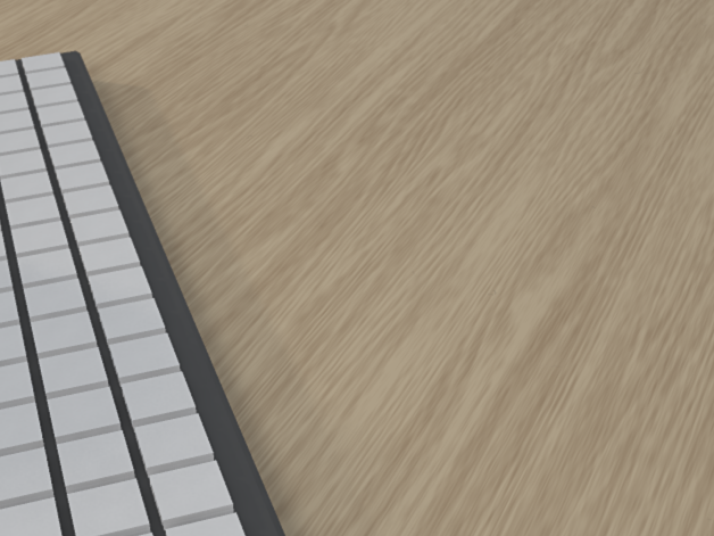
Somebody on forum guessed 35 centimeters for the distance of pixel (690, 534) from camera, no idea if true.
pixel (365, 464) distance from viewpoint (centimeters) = 29.9
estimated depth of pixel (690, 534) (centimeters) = 27.7
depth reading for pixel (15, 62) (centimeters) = 50.8
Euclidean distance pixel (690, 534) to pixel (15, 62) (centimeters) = 35.4
